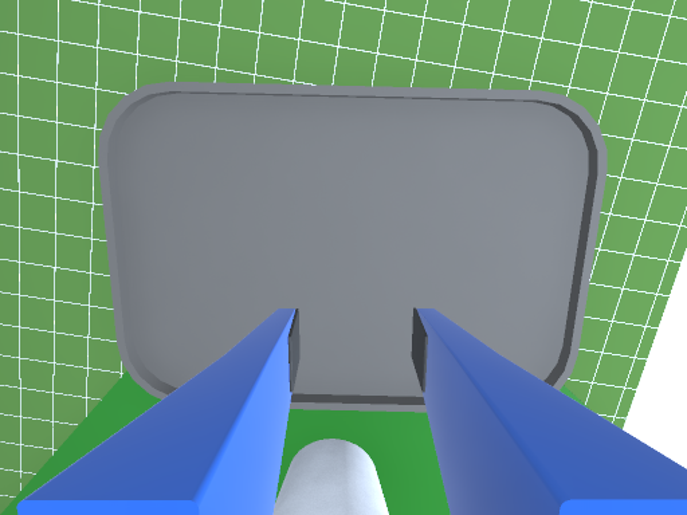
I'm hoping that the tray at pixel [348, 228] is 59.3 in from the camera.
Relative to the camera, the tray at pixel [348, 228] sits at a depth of 8.7 in.
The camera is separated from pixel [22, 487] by 10.4 in.
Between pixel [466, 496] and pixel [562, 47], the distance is 8 in.
